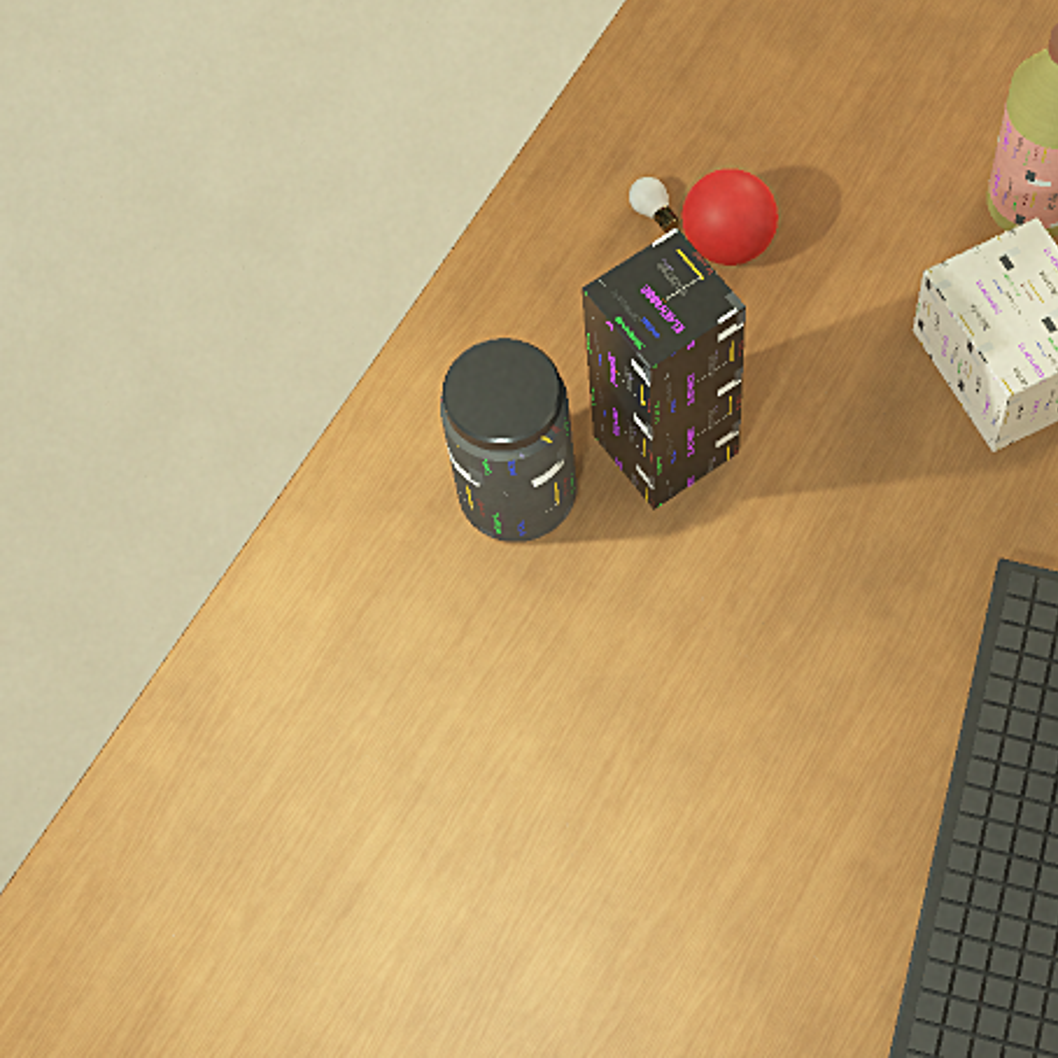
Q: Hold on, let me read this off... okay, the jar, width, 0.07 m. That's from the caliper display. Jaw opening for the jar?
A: 0.07 m.
